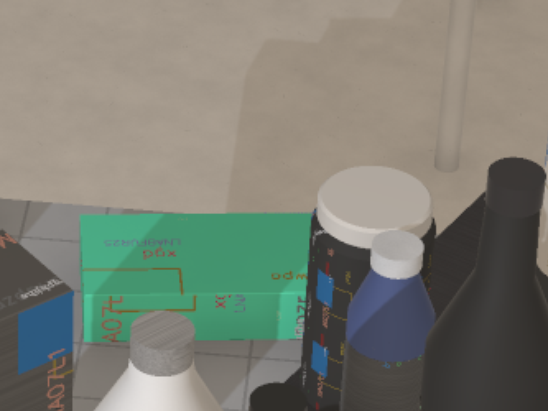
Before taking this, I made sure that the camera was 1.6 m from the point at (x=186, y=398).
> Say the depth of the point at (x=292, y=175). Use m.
3.8 m
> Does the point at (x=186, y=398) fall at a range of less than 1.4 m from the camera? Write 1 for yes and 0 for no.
0
